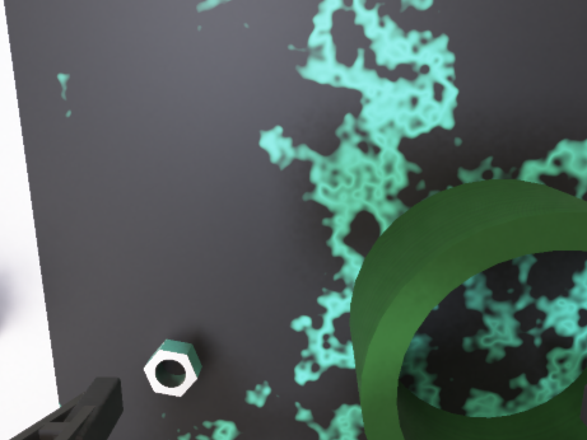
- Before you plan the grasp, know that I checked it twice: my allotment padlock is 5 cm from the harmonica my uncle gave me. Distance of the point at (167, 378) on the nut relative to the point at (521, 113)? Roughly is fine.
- 15 cm
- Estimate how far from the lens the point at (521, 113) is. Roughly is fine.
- 16 cm
